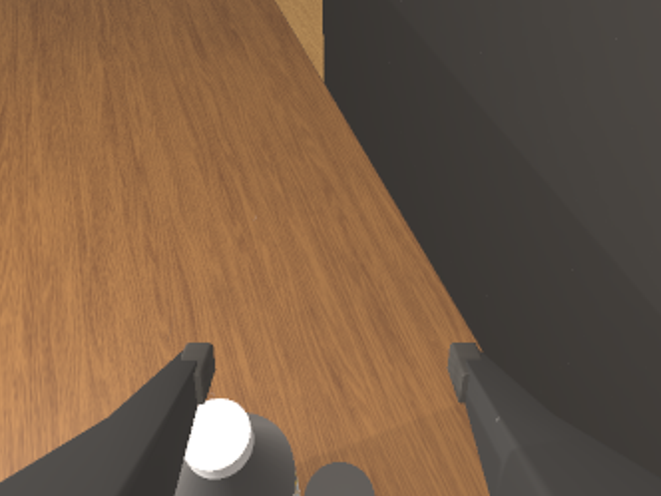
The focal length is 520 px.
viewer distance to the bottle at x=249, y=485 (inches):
9.6
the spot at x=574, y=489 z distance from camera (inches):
3.6
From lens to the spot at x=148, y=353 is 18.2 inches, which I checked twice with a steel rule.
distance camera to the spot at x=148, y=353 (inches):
18.2
